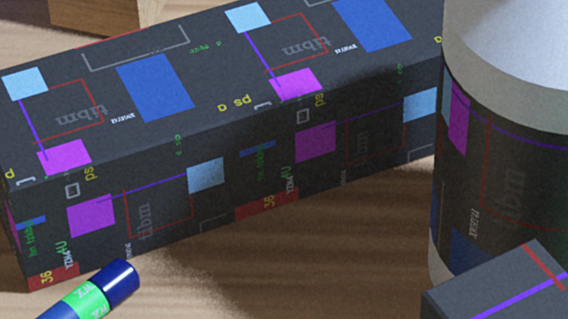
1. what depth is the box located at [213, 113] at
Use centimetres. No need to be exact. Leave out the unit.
40
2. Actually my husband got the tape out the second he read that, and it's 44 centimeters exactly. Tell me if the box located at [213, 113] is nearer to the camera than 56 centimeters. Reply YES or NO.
YES
